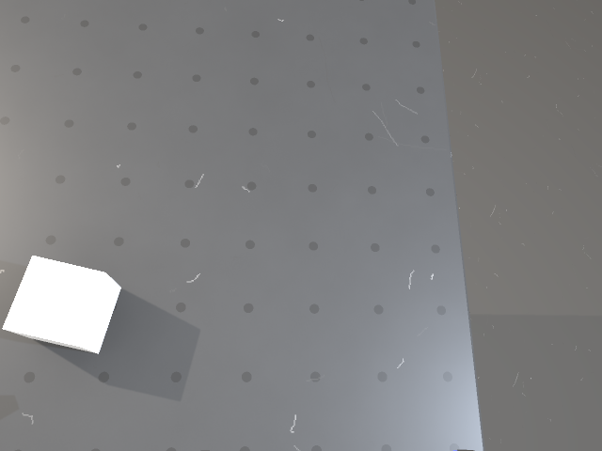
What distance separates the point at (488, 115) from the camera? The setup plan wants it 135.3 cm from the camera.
108.8 cm

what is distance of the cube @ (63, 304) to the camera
25.7 cm

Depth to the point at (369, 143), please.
34.7 cm

